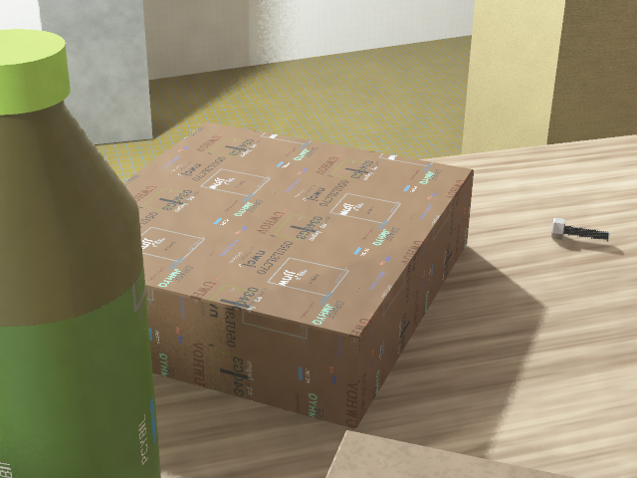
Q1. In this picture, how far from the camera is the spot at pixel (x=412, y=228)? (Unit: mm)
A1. 436 millimeters.

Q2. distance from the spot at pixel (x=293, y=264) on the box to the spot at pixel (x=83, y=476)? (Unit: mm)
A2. 140 millimeters.

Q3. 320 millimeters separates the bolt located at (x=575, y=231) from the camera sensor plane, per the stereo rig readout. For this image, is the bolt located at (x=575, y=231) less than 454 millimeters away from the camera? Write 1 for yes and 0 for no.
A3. 1

